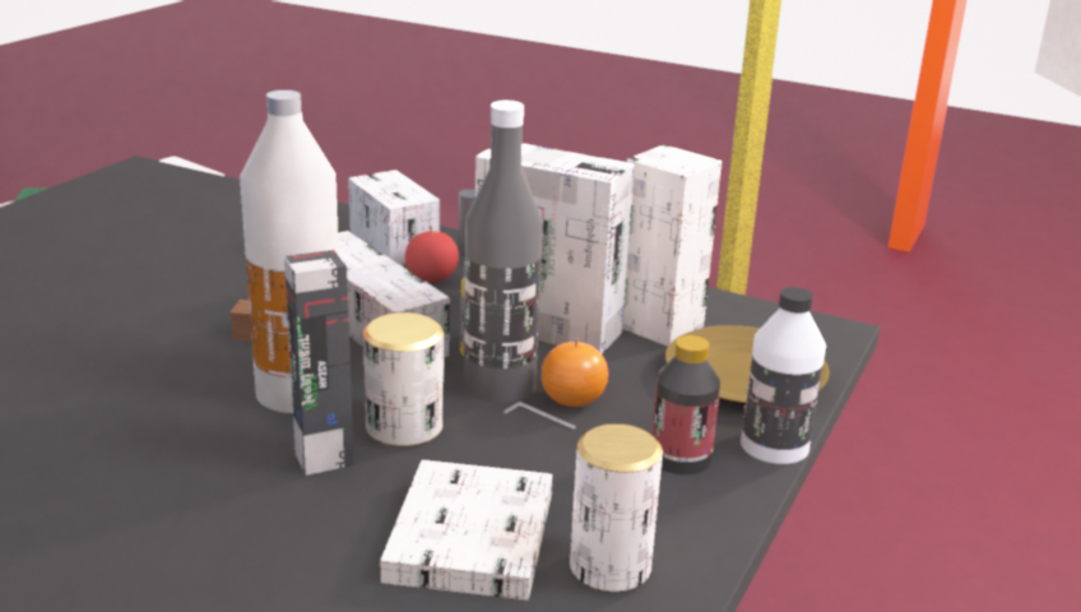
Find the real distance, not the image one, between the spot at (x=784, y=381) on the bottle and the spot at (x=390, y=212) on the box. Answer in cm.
58.7 cm

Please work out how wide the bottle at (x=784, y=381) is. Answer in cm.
6.4 cm

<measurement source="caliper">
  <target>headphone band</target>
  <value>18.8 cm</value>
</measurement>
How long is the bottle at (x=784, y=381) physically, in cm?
17.1 cm

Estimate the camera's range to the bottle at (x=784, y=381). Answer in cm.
110.4 cm

